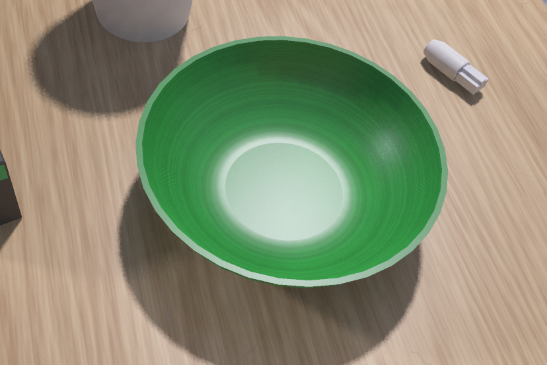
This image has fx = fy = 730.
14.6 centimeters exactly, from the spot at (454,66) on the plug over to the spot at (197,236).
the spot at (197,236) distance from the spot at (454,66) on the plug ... 14.6 centimeters
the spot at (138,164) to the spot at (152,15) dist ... 8.9 centimeters
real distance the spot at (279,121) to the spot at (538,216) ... 11 centimeters
